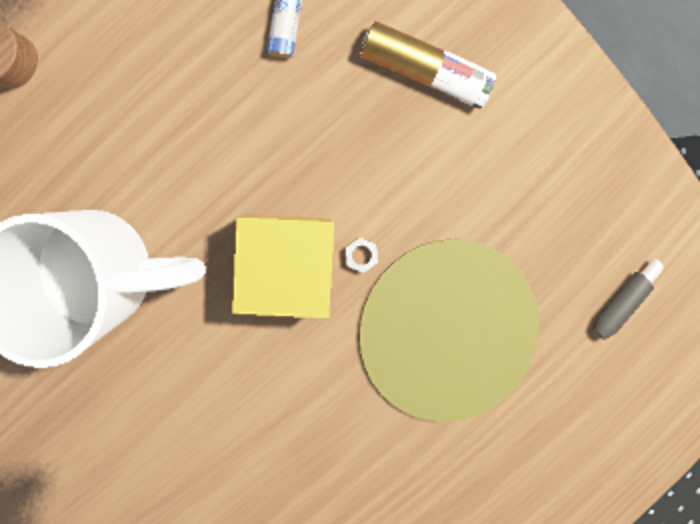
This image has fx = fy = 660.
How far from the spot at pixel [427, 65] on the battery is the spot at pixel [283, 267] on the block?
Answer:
126 millimeters.
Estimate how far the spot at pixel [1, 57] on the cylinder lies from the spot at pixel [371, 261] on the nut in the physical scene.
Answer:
222 millimeters.
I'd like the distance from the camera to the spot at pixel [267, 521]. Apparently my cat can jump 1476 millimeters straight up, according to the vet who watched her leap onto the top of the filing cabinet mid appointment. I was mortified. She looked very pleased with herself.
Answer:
367 millimeters.
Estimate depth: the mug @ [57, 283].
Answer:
339 millimeters.
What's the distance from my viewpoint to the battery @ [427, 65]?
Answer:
328 millimeters.
